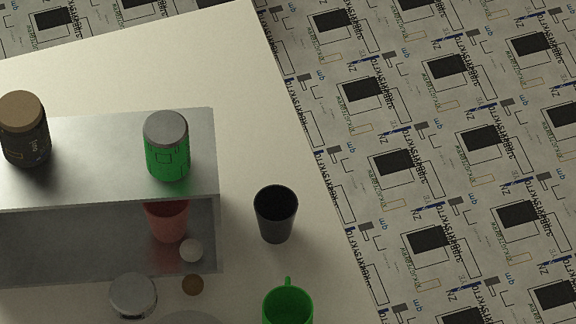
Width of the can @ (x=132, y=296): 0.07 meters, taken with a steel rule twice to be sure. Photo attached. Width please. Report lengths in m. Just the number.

0.07

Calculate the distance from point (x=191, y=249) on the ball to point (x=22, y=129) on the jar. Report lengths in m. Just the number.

0.35

